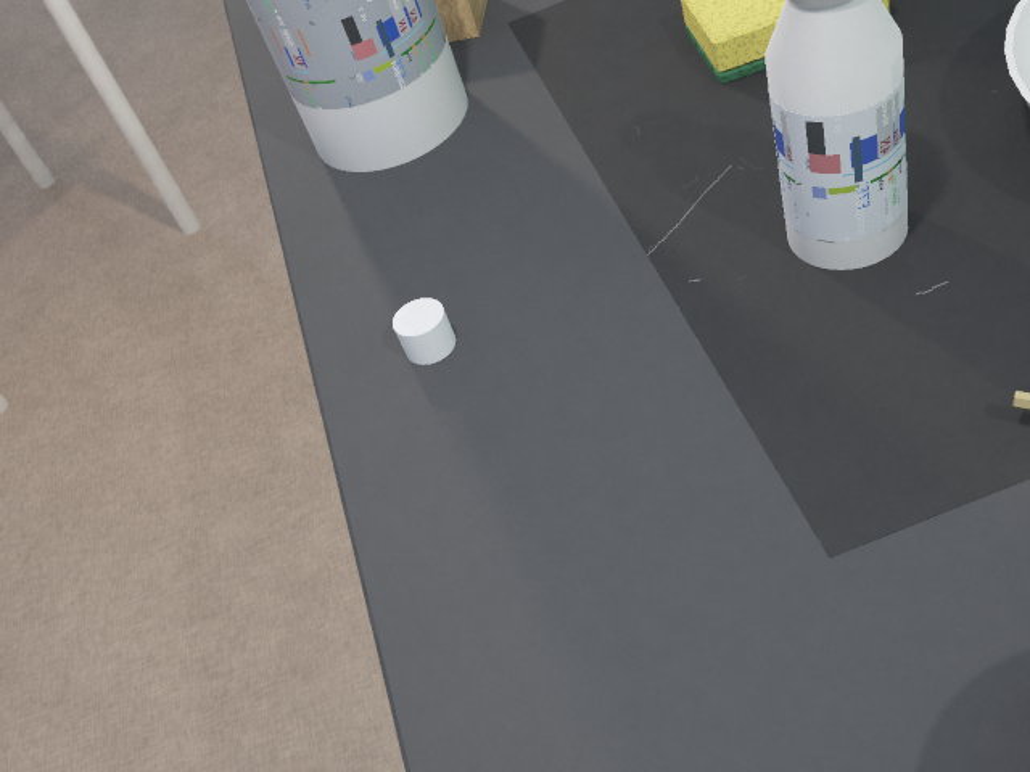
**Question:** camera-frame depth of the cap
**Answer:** ~48.8 cm

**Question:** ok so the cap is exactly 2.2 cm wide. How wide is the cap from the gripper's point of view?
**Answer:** 2.2 cm

